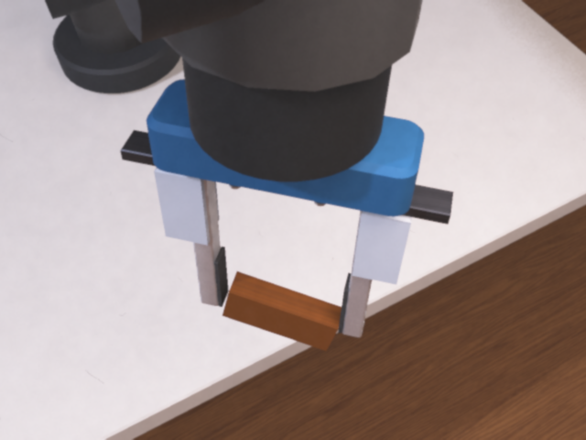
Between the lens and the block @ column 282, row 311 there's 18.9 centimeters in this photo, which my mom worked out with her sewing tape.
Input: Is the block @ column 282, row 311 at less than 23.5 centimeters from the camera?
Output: yes
